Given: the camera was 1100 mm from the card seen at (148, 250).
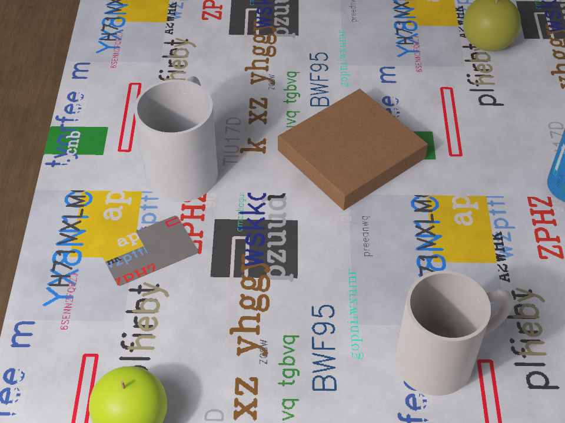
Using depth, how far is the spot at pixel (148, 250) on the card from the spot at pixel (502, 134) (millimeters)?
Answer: About 490 mm.
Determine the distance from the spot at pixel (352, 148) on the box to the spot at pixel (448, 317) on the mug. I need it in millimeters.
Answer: About 270 mm.
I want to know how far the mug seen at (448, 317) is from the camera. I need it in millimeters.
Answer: About 1005 mm.
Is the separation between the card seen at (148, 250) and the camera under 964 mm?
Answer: Nope.
